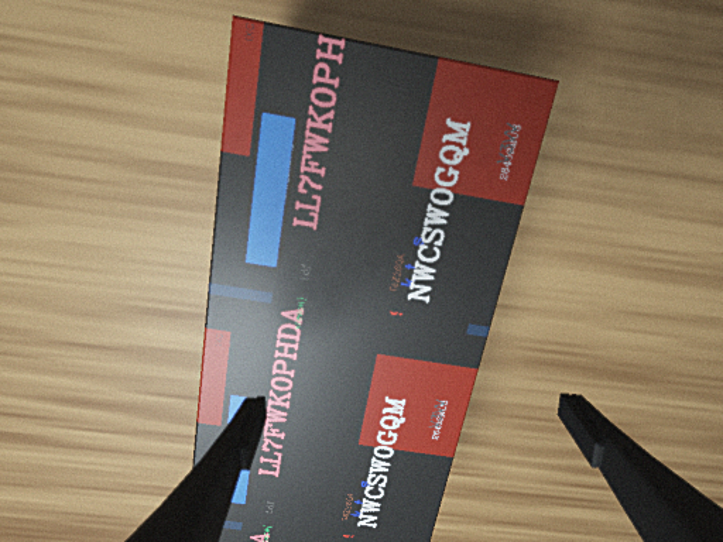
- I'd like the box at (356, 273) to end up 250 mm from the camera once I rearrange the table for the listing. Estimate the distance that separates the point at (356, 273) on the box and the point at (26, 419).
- 174 mm
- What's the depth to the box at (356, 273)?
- 127 mm
